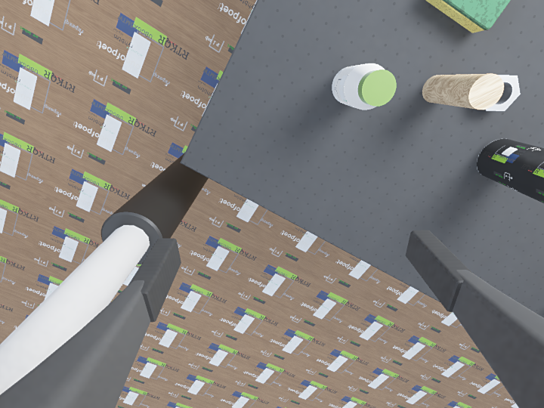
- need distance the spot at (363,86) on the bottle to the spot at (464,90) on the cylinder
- I'd say 10.6 cm.
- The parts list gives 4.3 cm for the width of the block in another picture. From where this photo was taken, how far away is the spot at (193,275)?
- 142.3 cm or so.
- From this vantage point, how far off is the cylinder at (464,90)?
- Looks like 26.5 cm.
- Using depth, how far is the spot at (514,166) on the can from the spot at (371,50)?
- My estimate is 21 cm.
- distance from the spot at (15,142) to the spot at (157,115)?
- About 61.4 cm.
